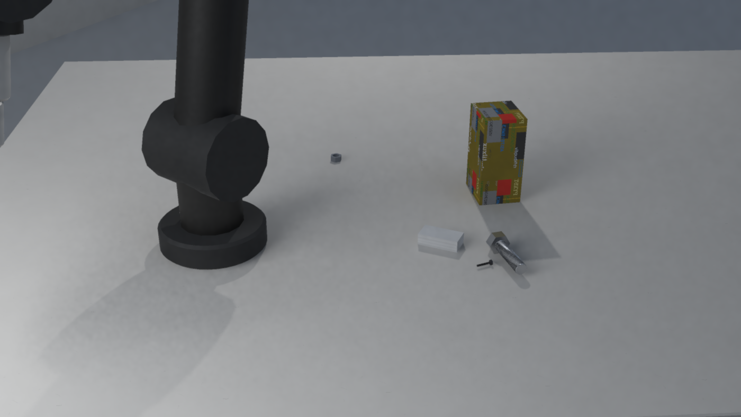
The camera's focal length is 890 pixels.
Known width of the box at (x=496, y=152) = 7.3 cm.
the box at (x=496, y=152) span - 12.5 cm.
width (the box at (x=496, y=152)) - 7.3 cm.
